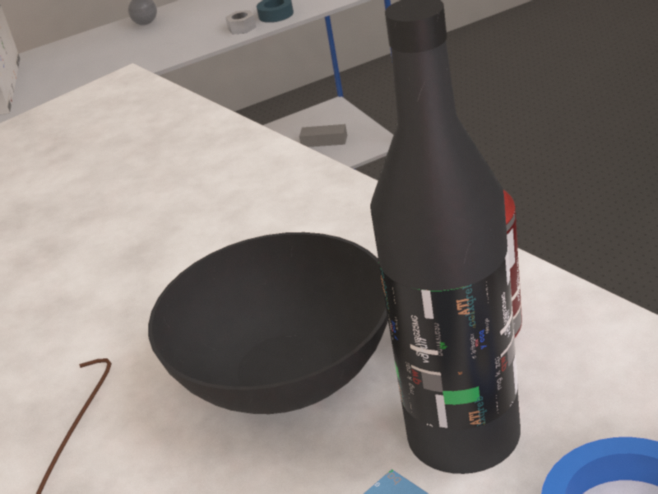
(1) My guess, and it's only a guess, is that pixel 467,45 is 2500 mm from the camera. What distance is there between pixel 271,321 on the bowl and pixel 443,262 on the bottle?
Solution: 270 mm
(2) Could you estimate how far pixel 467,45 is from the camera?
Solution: 3273 mm
